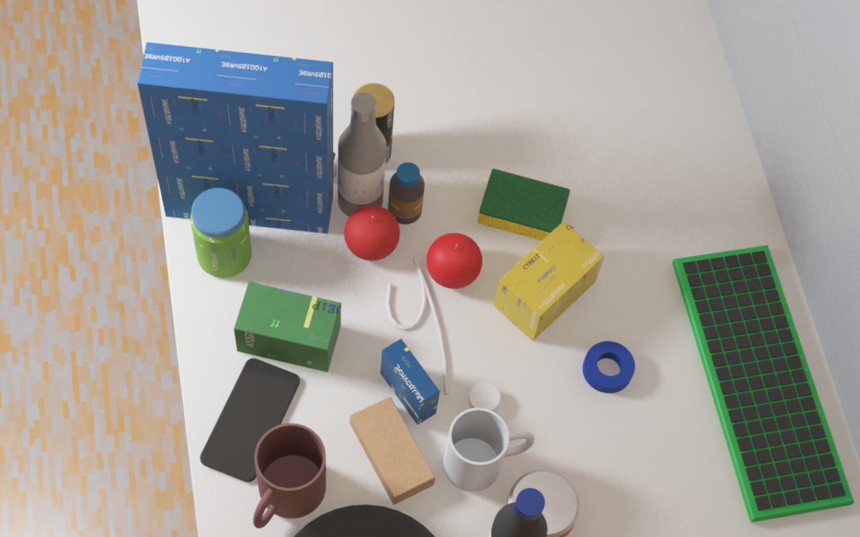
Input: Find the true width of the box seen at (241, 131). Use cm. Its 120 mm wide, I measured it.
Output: 12
